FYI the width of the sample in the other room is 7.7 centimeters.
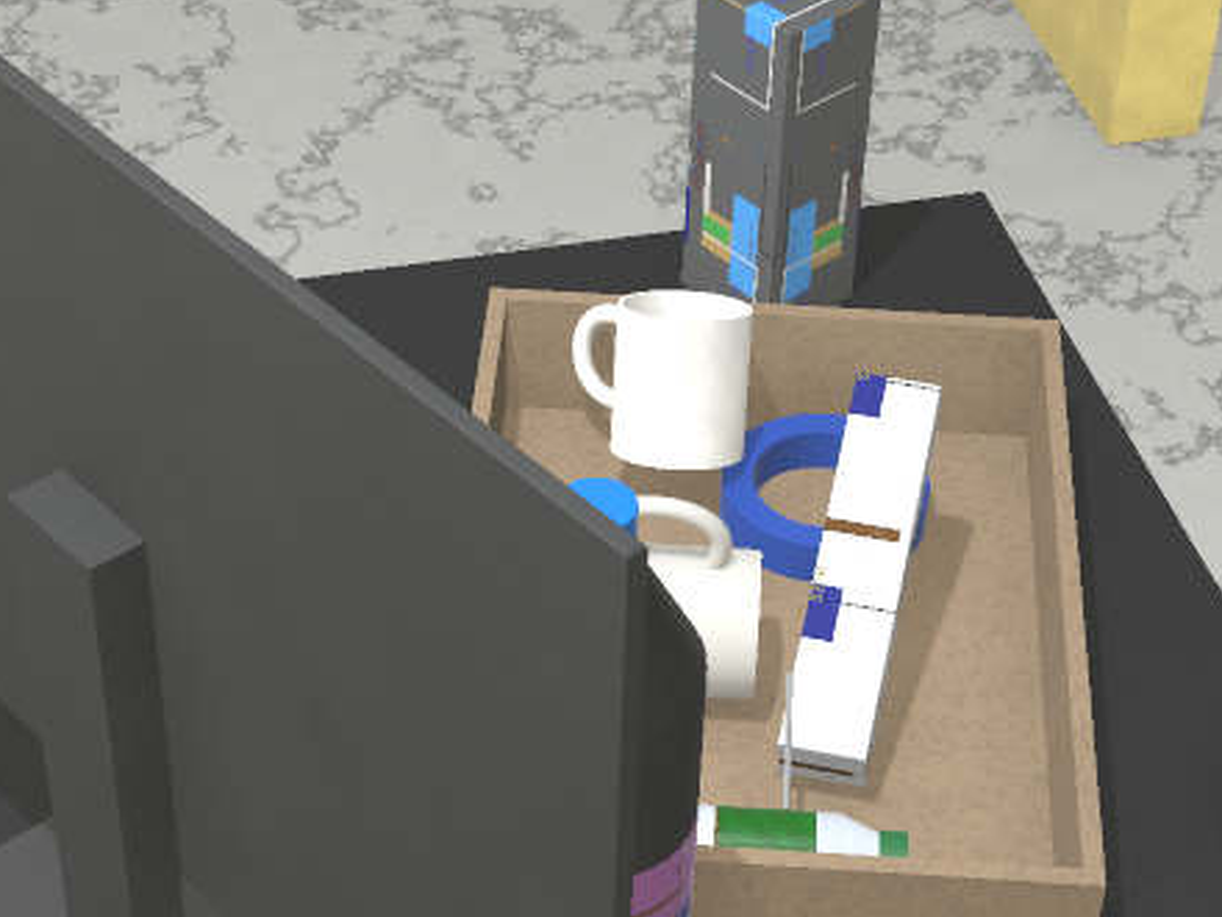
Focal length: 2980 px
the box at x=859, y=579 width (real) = 4.2 centimeters.
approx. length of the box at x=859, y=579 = 20.3 centimeters.
